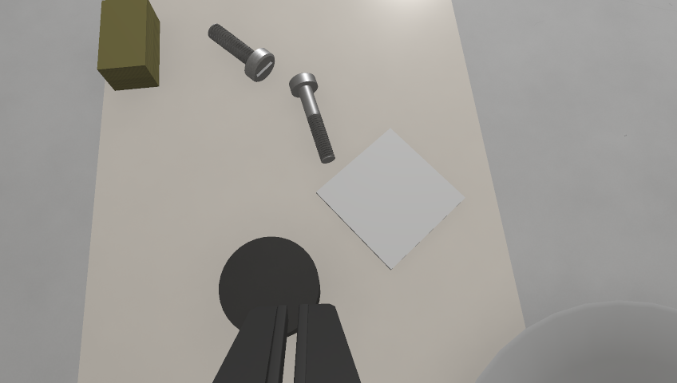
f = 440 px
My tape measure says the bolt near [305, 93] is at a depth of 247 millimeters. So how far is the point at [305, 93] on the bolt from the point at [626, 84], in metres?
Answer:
Roughly 0.193 m.
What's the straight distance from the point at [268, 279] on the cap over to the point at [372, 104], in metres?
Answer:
Roughly 0.12 m.
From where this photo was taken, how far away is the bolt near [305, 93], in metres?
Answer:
0.247 m.
